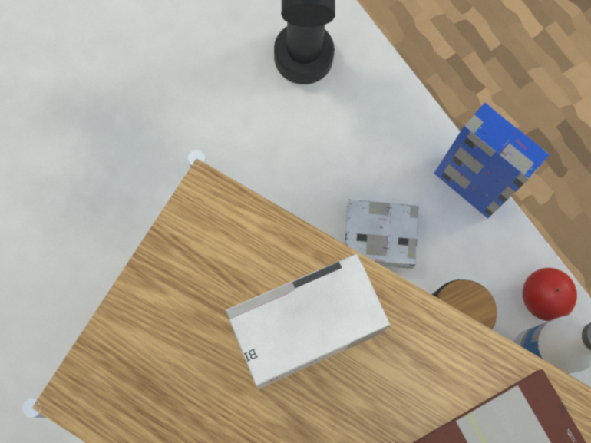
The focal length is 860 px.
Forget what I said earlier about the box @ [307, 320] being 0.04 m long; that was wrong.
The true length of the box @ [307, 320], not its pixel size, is 0.109 m.
